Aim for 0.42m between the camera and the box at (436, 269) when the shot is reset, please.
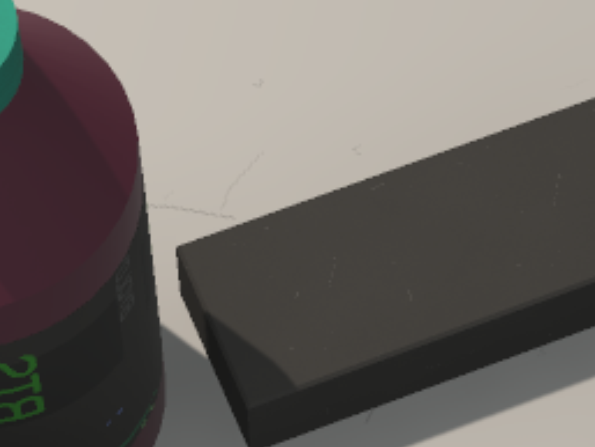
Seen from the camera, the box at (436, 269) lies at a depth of 0.72m.
